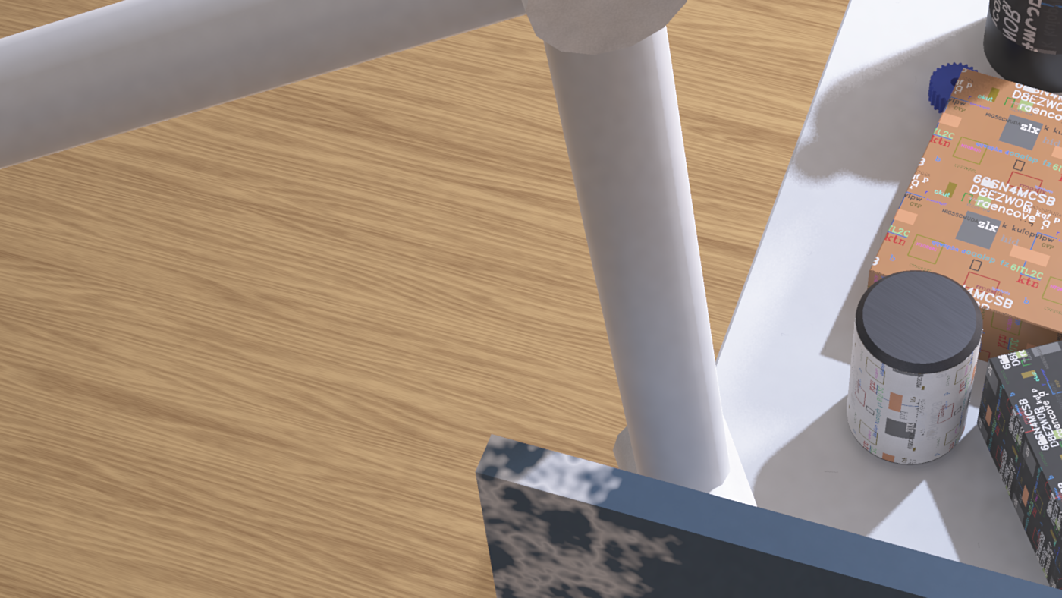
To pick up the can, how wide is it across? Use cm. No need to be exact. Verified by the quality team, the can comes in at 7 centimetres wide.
7 centimetres
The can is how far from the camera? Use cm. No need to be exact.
approximately 120 centimetres
